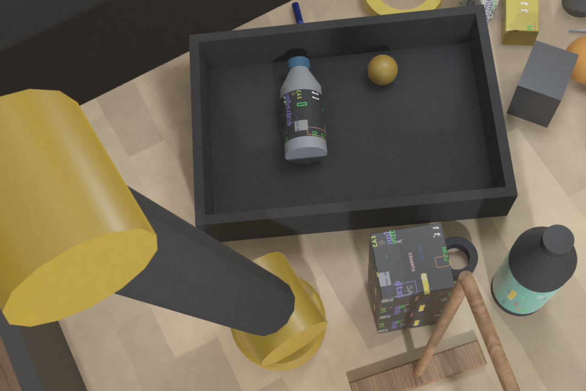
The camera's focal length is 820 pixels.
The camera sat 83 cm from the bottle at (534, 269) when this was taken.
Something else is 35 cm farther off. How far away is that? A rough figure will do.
118 cm
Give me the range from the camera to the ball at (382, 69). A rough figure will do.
about 106 cm
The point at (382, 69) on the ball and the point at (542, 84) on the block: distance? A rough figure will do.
about 20 cm
